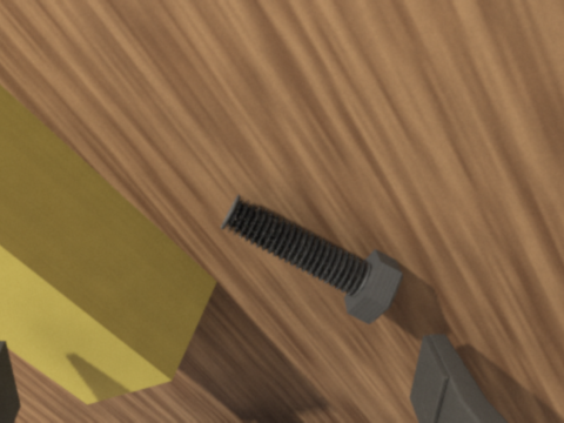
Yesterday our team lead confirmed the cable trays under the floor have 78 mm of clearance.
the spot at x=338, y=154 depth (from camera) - 129 mm
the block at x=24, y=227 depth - 133 mm
